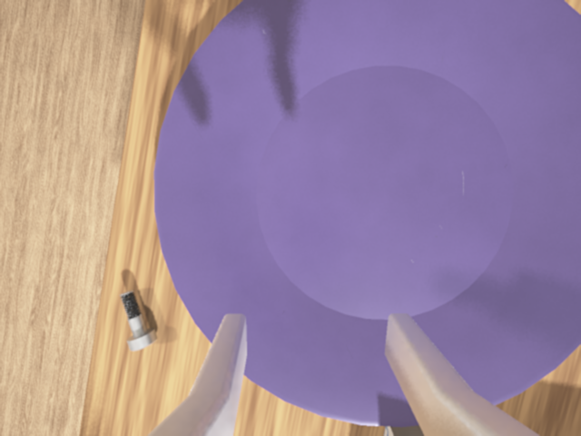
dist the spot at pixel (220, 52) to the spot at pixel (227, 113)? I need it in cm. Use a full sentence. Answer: Measured in 3D, the distance from the spot at pixel (220, 52) to the spot at pixel (227, 113) is 3 centimeters.
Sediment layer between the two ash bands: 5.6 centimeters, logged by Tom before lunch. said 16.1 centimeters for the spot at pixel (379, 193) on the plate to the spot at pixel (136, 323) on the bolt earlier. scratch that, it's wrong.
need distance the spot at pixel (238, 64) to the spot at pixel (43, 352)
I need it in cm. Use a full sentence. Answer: The 3D distance between the spot at pixel (238, 64) and the spot at pixel (43, 352) comes to 133.7 centimeters.
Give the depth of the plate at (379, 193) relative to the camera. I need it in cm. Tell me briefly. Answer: The depth of the plate at (379, 193) is 16.8 centimeters.
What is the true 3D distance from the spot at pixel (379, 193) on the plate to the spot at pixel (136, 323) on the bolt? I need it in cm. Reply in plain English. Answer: Straight-line distance, the spot at pixel (379, 193) on the plate to the spot at pixel (136, 323) on the bolt: 15.6 centimeters.
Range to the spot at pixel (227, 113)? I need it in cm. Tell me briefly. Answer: The spot at pixel (227, 113) sits 16.2 centimeters from the camera.
